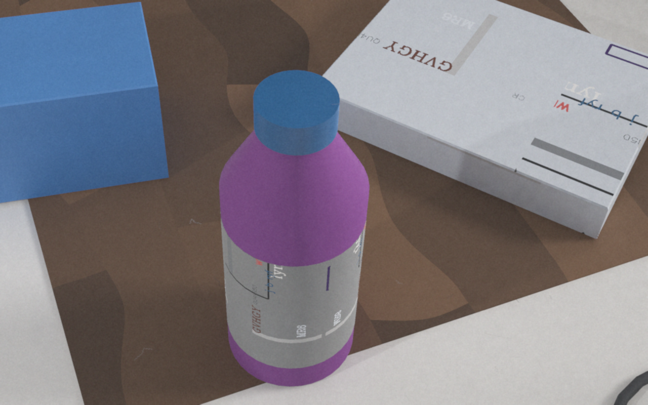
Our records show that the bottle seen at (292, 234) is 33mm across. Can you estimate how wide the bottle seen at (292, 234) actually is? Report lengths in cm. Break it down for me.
True size ≈ 3.3 cm (from the question)
Answer: 3.3 cm
